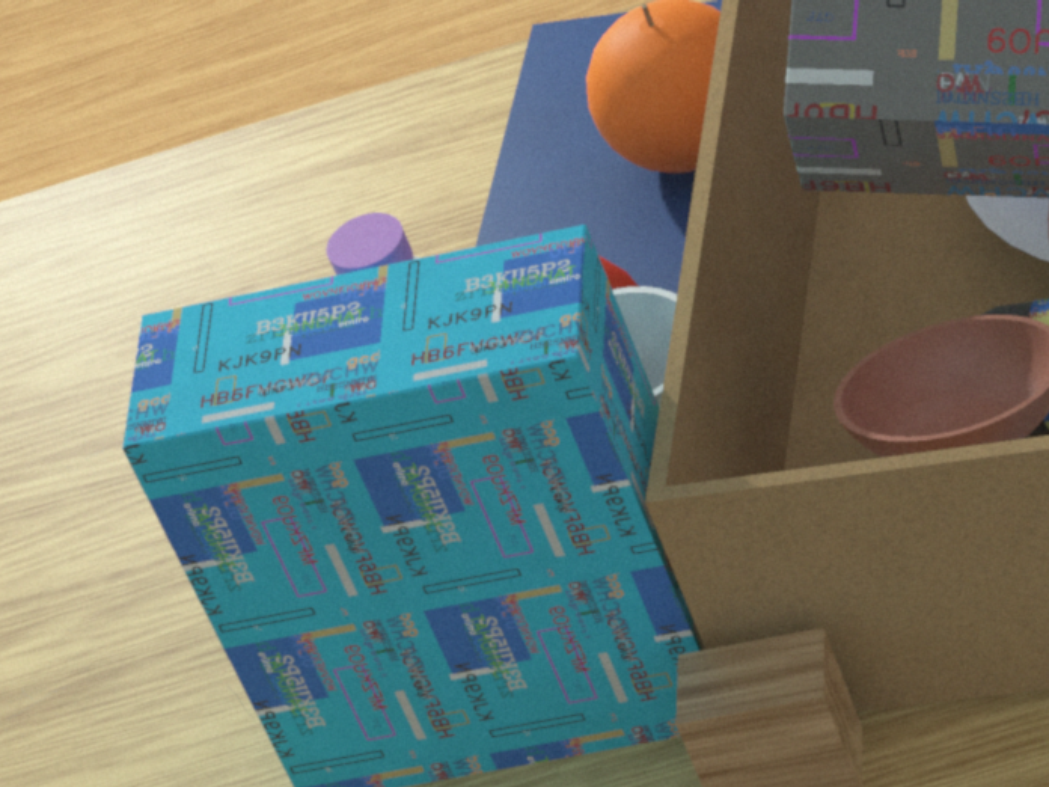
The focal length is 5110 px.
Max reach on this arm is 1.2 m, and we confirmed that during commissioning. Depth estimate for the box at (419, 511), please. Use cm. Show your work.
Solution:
Real size ~ 17.3 cm
Edge pixels: (184, 572), (648, 477)
Size in pixels = sqrt((648 - 184)**2 + (572 - 477)**2) = 474 px
Distance from the camera = focal length * real size / size in pixels = 5110 * 17.3 / 474 = 186.5 cm
